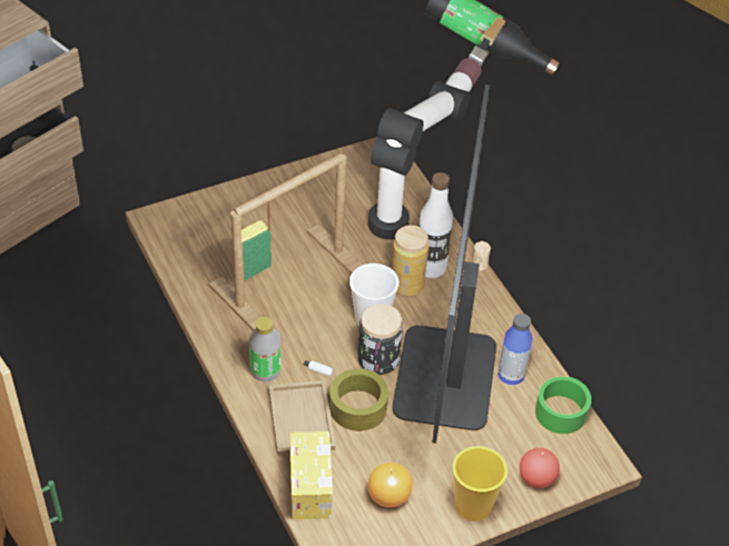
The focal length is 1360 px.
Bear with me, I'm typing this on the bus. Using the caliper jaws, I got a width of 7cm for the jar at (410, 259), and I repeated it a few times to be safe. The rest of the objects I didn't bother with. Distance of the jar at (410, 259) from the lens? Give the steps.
True size = 7.0 cm (as stated)
Opposite edges: (393, 259), (427, 262)
Size in pixels = sqrt((427 - 393)^2 + (262 - 259)^2) = 34 px
Distance from the camera = focal length * true size / size in pixels = 1360 * 7.0 / 34 = 280.0 cm
